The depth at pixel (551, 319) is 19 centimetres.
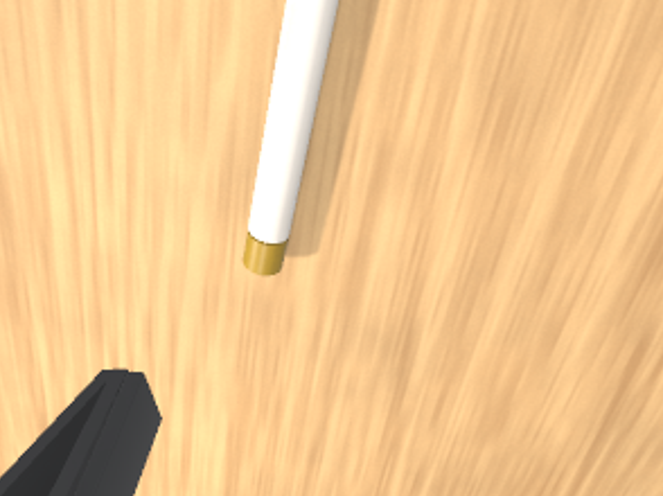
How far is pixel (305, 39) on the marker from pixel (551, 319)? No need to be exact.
9 centimetres
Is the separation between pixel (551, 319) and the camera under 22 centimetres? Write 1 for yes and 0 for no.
1
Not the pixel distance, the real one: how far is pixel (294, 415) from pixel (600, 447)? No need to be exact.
9 centimetres
